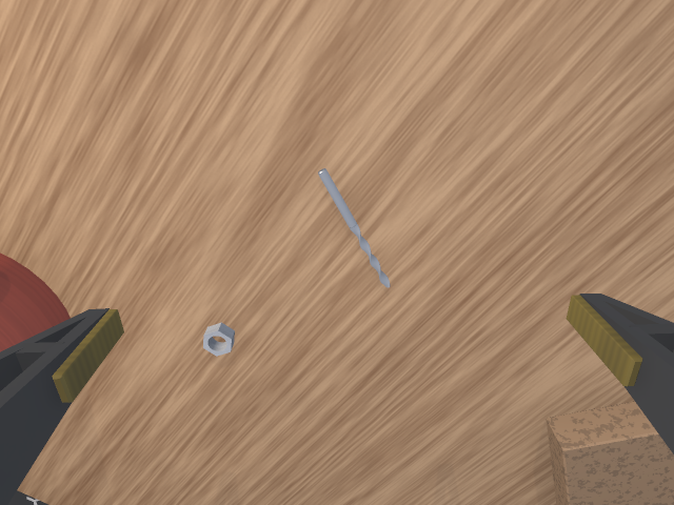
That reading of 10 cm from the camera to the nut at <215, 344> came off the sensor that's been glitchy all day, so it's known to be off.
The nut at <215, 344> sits 20.8 cm from the camera.
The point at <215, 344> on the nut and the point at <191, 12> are 13.9 cm apart.
